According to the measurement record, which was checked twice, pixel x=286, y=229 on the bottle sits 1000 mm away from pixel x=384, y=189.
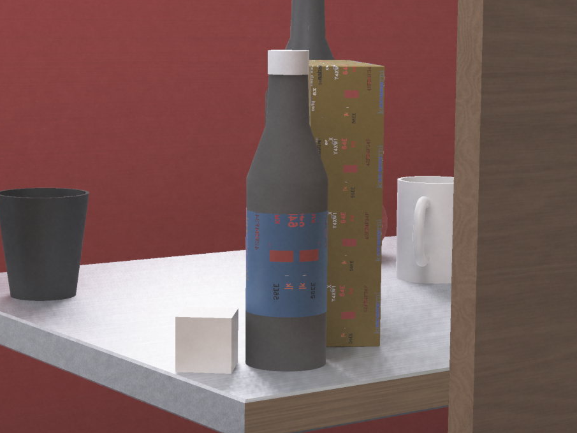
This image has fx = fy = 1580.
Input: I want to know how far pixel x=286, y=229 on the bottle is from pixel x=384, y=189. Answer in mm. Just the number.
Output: 1000
